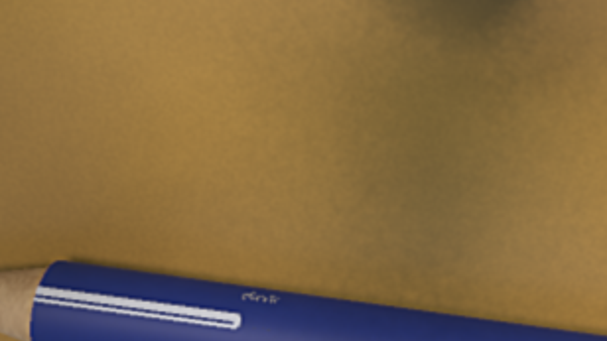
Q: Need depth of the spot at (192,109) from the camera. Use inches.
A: About 5.3in.
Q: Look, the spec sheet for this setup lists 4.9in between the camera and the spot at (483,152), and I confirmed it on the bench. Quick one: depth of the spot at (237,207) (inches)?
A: The camera is 5.3in from the spot at (237,207).
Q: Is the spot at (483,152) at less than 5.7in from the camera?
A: Yes
